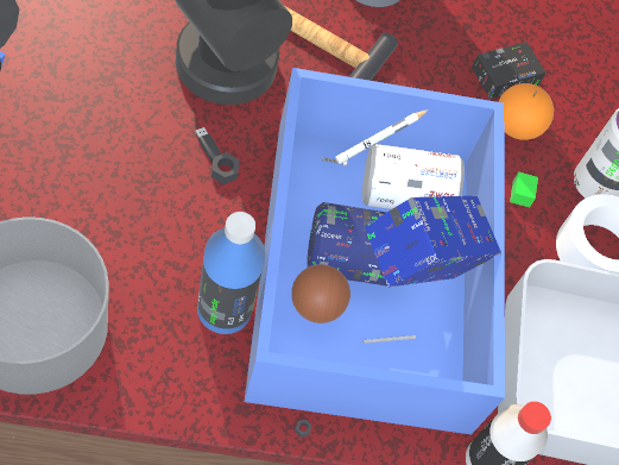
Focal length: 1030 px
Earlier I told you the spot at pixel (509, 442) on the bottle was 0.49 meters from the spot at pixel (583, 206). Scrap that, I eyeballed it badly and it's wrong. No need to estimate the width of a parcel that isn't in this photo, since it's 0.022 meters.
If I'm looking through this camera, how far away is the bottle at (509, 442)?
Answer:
1.049 meters from the camera.
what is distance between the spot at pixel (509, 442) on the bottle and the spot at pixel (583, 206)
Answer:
Straight line: 0.37 meters.
